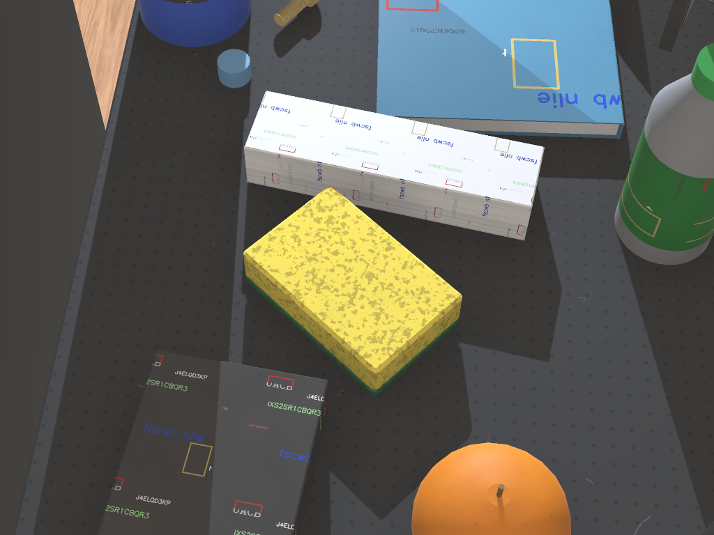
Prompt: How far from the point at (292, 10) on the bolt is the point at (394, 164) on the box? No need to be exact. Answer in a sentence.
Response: Going straight from the point at (394, 164) on the box to the point at (292, 10) on the bolt covers 16 cm.

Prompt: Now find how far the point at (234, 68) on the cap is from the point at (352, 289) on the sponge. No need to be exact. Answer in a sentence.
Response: In the real scene, the point at (352, 289) on the sponge and the point at (234, 68) on the cap are separated by 19 cm, point to point.

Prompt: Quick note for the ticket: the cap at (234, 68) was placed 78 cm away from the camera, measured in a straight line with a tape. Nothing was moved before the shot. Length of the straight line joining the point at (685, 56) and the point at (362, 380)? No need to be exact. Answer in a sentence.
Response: Measured in 3D, the distance from the point at (685, 56) to the point at (362, 380) is 33 cm.

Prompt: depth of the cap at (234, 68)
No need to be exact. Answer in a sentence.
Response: Seen from the camera, the cap at (234, 68) lies at a depth of 78 cm.

